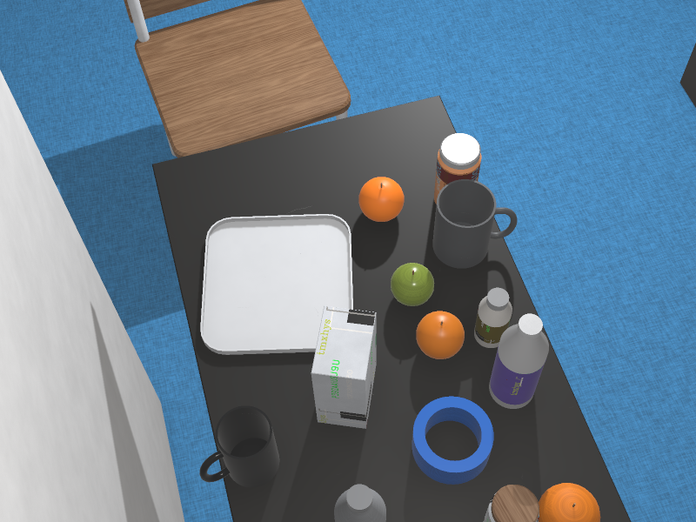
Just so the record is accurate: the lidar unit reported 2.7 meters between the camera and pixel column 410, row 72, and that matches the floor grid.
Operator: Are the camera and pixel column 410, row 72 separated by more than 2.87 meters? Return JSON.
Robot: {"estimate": false}
